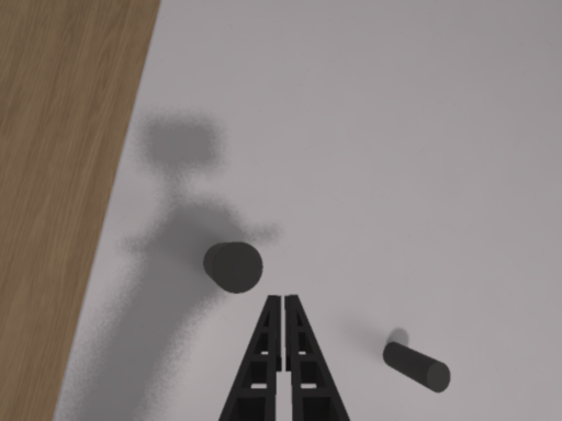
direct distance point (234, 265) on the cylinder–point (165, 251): 9.5 centimetres.
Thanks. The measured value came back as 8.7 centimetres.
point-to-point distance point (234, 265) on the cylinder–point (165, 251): 8.7 centimetres.
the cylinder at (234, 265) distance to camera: 21.4 centimetres.
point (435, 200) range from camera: 36.2 centimetres.
